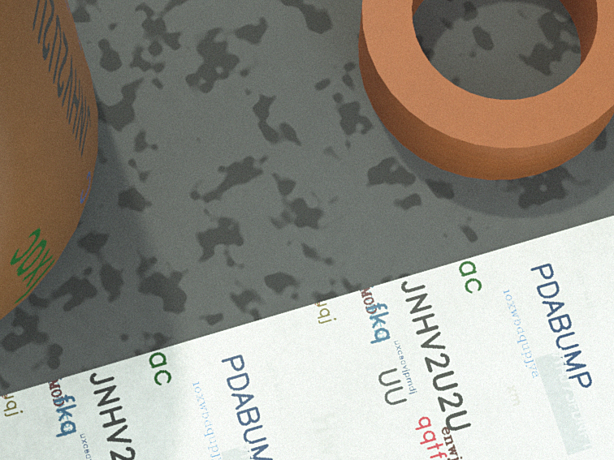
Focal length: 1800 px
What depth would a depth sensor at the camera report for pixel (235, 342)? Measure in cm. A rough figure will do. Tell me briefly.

Its depth is about 31 centimeters.

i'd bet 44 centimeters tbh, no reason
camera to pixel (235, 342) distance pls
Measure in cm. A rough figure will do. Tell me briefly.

31 centimeters or so.

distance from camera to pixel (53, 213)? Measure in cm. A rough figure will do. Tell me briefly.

Roughly 29 centimeters.

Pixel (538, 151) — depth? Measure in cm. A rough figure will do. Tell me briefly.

Roughly 31 centimeters.

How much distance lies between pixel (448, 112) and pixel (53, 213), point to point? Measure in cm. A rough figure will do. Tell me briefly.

About 7 centimeters, straight-line.

